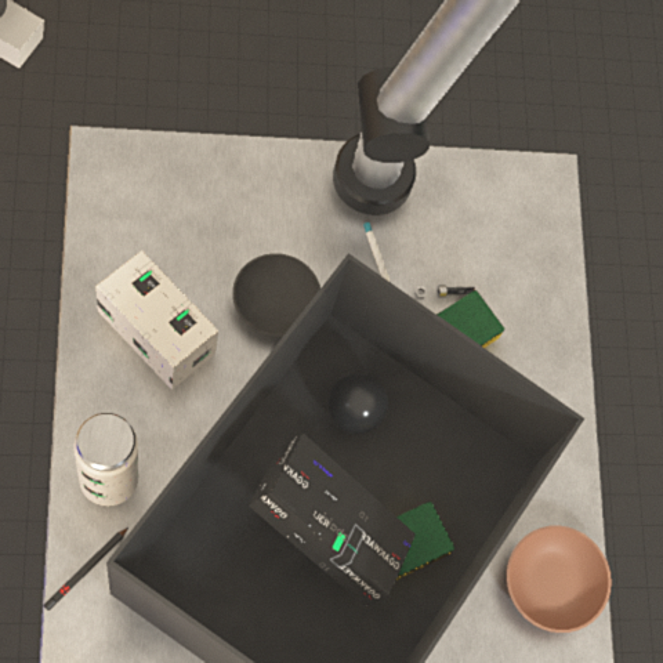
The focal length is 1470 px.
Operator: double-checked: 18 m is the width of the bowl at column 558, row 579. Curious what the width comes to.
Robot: 18 m can't be right. It looks like about 0.11 m.
